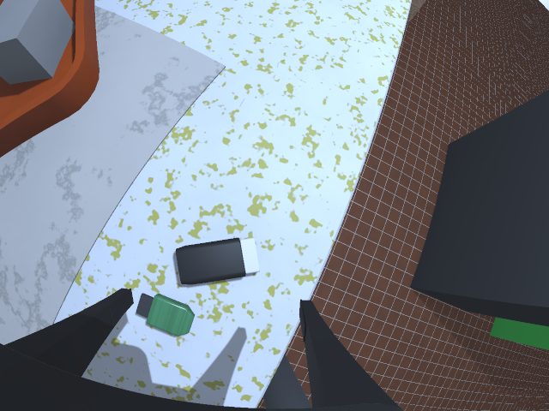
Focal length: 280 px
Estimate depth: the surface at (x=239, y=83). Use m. about 0.196 metres
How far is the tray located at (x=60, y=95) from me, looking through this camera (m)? about 0.149 metres
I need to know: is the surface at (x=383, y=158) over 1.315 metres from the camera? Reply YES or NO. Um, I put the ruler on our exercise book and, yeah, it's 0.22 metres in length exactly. NO
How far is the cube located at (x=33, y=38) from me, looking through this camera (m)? about 0.132 metres
